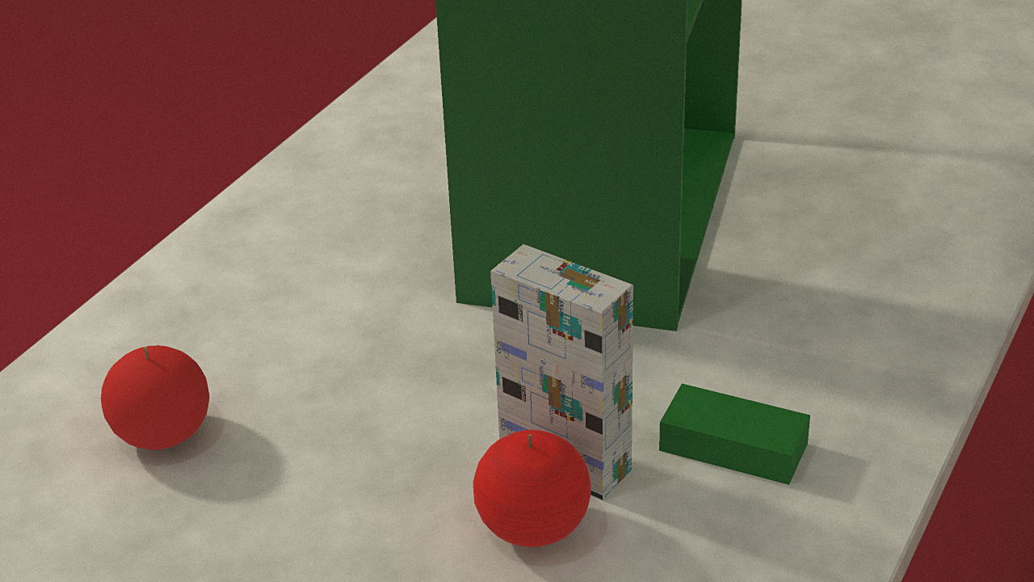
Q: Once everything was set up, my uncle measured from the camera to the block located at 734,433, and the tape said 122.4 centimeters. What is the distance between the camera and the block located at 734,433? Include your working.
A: Distance ≈ 122.4 cm (as stated)
Answer: 122.4 cm
